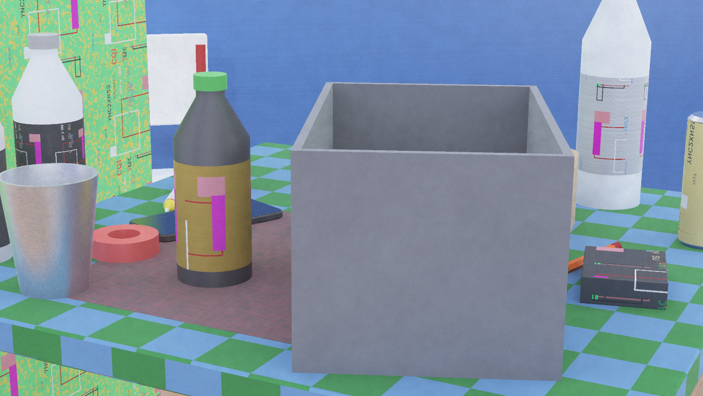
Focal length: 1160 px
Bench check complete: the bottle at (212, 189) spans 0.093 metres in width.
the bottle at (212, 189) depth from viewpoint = 1.397 metres
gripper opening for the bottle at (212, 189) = 0.093 metres
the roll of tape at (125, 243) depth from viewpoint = 1.516 metres
